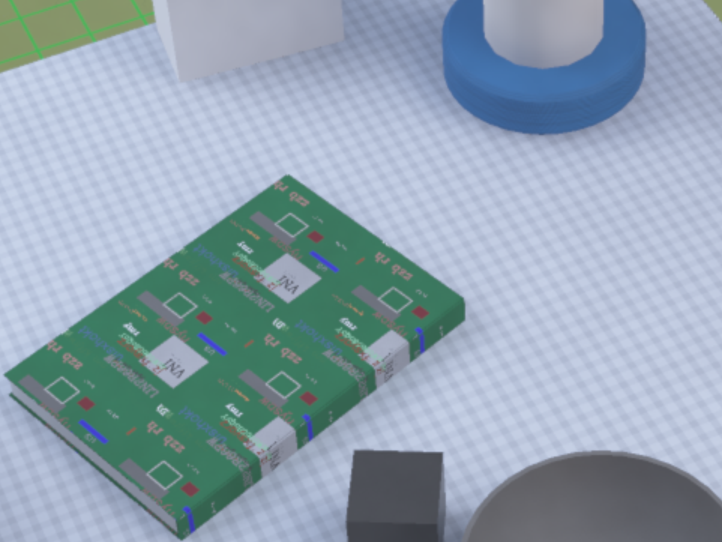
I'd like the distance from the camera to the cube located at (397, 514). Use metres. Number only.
1.25
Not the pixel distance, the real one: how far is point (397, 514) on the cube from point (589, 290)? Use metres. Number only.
0.23
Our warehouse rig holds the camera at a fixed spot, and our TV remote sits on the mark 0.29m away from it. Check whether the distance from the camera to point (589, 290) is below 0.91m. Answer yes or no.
no
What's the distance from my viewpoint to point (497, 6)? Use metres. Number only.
1.48
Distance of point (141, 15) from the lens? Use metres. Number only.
2.6
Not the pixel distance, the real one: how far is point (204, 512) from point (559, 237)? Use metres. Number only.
0.29
